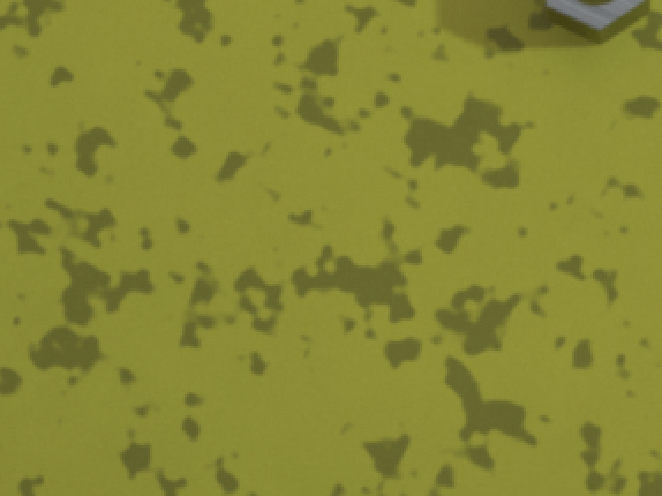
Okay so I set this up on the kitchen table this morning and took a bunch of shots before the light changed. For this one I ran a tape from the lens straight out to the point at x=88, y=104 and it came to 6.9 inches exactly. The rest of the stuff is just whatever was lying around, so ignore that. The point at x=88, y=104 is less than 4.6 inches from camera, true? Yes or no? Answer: No
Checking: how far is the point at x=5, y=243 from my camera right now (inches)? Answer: 6.9 inches
